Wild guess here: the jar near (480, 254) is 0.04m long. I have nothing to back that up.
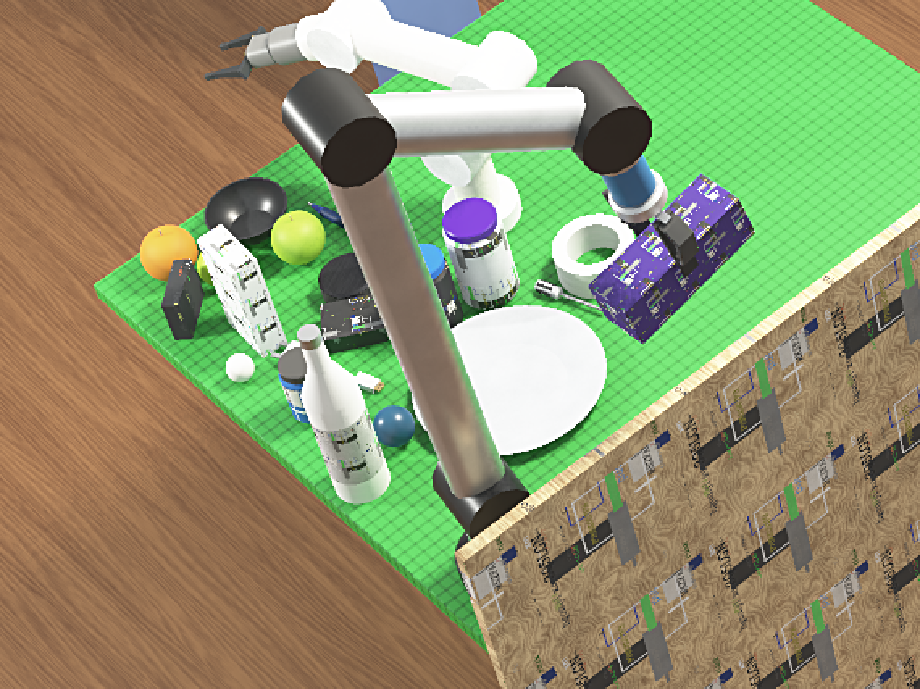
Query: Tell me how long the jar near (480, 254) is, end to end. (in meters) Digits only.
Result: 0.16
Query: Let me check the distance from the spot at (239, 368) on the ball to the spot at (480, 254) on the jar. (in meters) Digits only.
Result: 0.37
